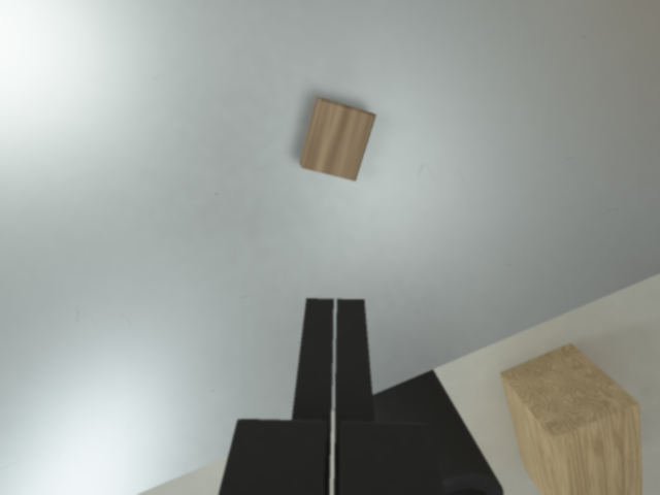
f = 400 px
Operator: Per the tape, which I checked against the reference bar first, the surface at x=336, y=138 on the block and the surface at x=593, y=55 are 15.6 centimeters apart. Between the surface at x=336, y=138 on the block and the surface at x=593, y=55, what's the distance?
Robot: Straight line: 15.6 centimeters.
